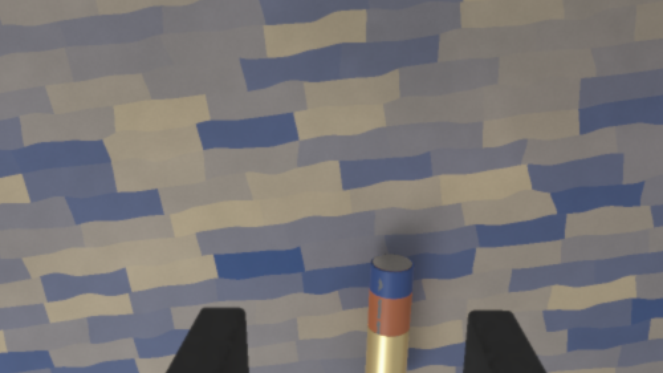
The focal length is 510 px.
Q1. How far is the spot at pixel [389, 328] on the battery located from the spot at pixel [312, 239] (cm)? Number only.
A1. 3.9

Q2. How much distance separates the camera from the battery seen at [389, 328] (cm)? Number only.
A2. 16.3

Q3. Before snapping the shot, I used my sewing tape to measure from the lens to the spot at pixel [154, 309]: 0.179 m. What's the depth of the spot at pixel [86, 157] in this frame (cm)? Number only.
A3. 16.4

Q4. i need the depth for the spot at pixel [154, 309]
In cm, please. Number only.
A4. 17.9

